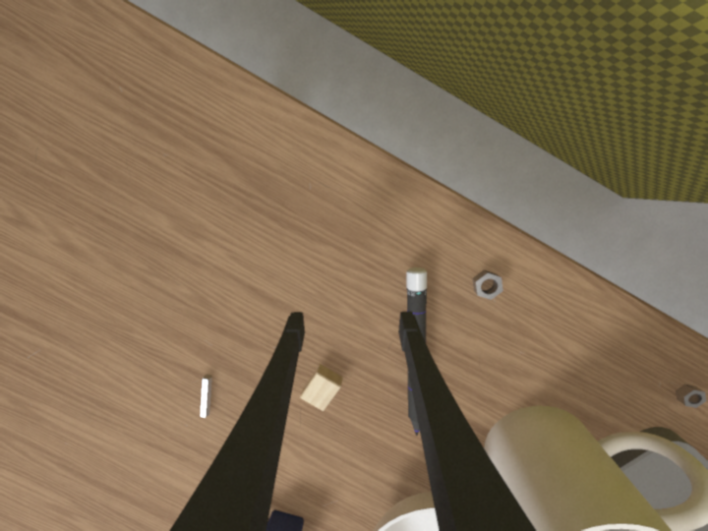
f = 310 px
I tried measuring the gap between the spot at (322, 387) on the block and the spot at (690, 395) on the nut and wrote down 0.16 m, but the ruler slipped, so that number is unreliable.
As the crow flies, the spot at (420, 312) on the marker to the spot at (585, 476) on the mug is 0.127 m.
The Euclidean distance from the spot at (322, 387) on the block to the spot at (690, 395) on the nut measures 0.252 m.
